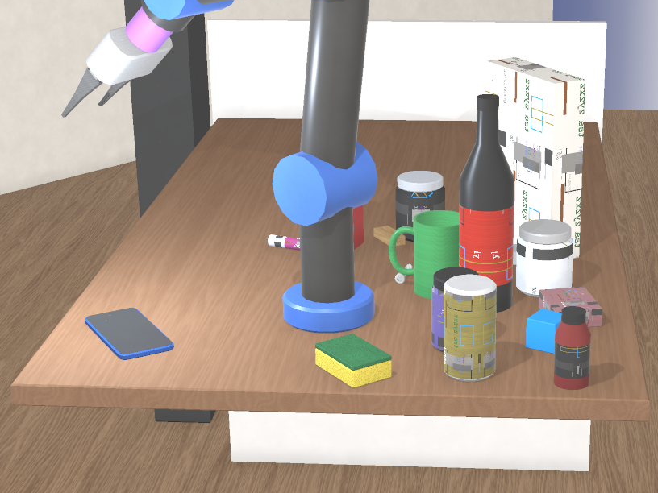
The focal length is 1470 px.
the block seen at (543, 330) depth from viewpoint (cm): 192
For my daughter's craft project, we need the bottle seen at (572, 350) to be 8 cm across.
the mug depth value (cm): 209
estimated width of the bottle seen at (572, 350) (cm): 4
